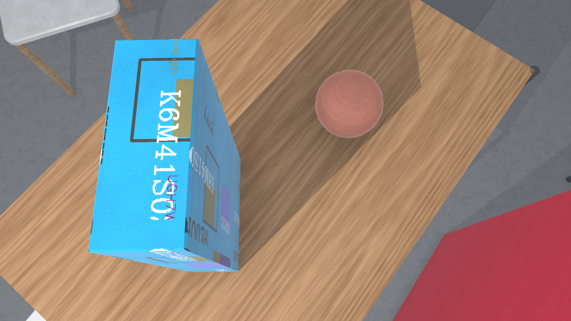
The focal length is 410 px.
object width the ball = 2.1 in
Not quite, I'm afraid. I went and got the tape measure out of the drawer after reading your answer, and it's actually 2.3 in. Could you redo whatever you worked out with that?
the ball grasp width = 2.3 in
